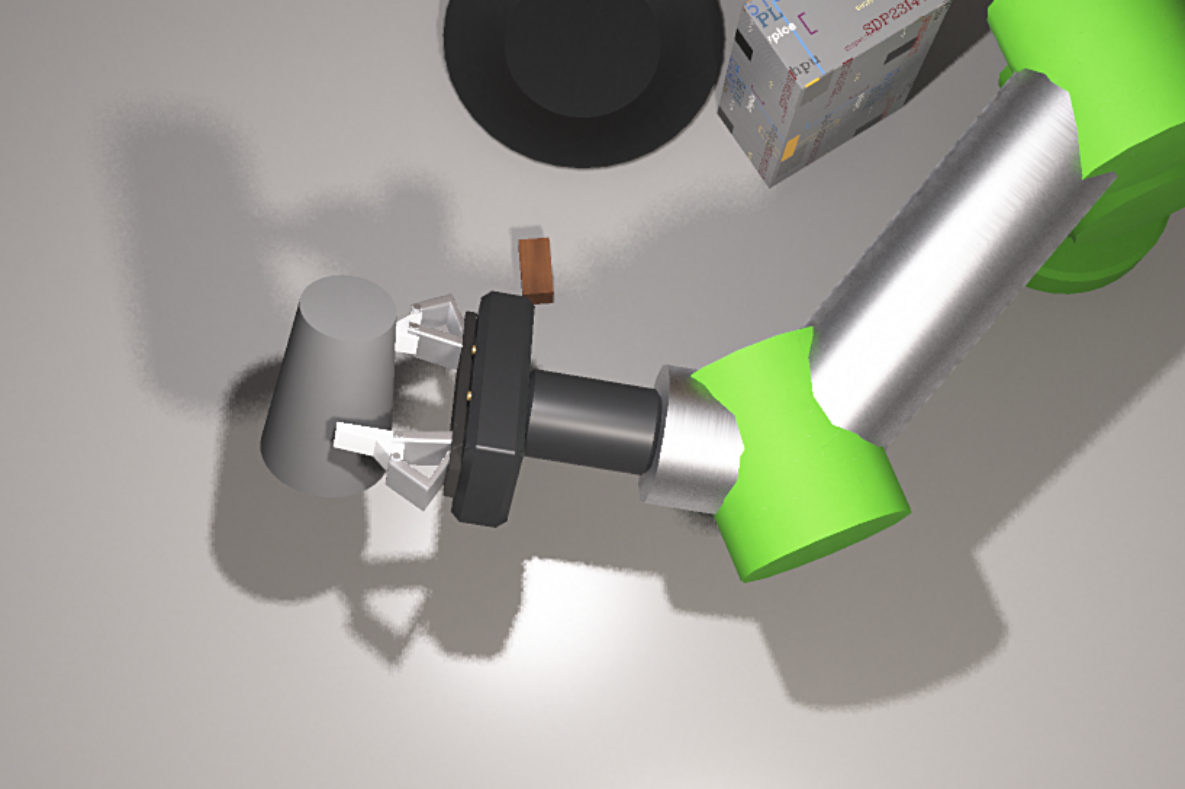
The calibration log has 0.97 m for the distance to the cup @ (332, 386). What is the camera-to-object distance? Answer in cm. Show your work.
Distance ≈ 97.0 cm, as given
No estimate is needed, so the answer is 97.0 cm.
